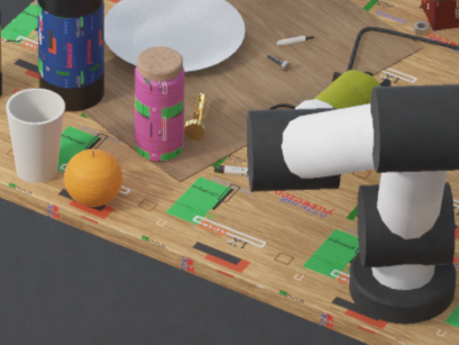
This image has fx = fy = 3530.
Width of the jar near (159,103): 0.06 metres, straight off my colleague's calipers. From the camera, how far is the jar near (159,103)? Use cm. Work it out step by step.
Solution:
Real size: about 6.0 cm, as given
Edge pixels: (135, 103), (183, 103)
Size in pixels = 183 - 135 = 48 px
Distance = focal length * real size / size in pixels = 3530 * 6.0 / 48 = 441.2 cm
